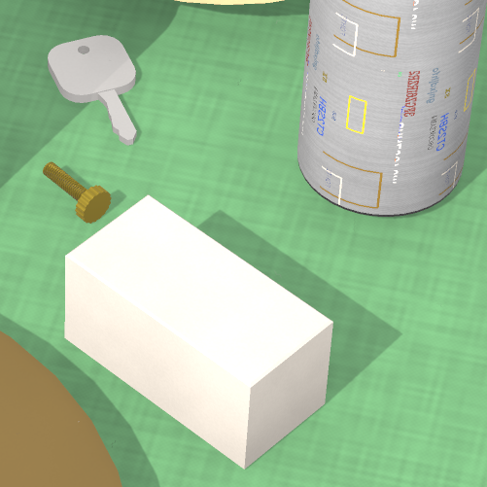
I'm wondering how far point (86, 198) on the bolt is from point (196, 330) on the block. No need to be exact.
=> 4 inches.
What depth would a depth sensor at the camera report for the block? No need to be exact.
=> 34 inches.
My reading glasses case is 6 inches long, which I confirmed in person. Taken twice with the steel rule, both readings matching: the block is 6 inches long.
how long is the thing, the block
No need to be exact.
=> 6 inches.
